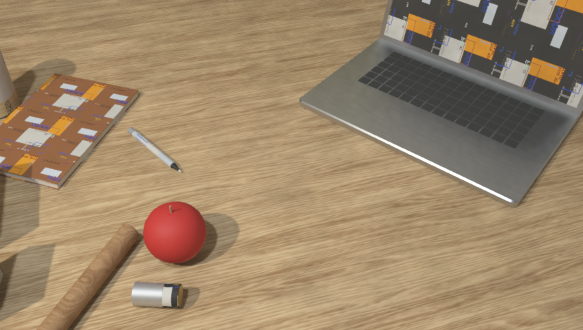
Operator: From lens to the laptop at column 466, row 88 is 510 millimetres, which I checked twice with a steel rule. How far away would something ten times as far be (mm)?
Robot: 5100 millimetres
